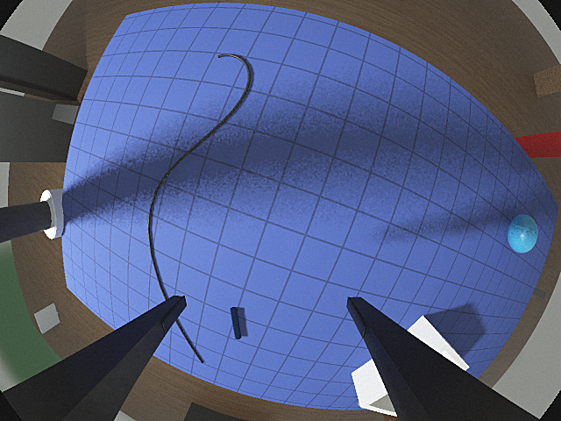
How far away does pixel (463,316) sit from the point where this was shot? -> about 0.199 metres
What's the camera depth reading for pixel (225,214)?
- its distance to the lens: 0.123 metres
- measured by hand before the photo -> 0.123 metres
